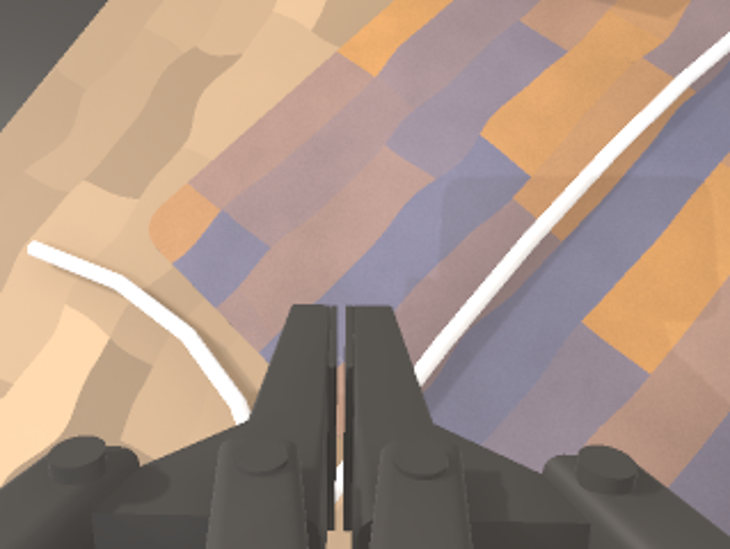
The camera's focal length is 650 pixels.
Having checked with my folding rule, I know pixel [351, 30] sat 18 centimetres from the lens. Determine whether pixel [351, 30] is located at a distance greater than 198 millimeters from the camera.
no
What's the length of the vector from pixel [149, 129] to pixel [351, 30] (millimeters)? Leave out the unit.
62
